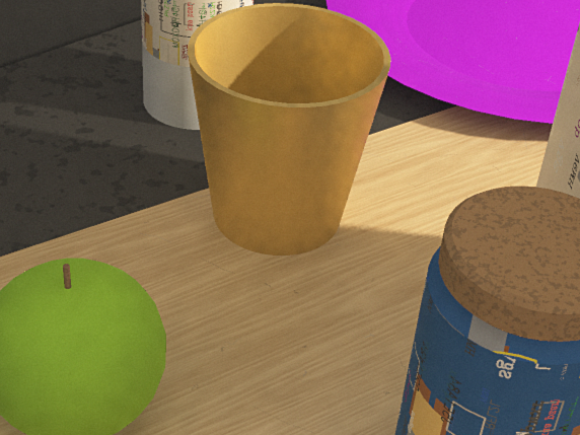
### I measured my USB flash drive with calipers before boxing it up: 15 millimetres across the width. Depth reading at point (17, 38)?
741 millimetres

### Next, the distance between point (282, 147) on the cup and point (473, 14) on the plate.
294 millimetres

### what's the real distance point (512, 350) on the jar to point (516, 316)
12 millimetres

